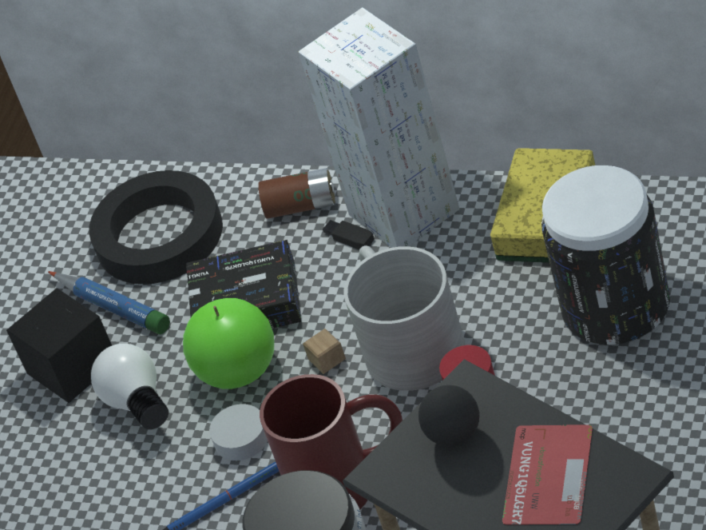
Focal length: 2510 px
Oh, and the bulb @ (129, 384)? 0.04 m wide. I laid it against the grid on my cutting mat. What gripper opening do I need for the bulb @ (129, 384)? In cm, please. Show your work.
True size ≈ 4.0 cm (given)
No estimate is needed, so the answer is 4.0 cm.
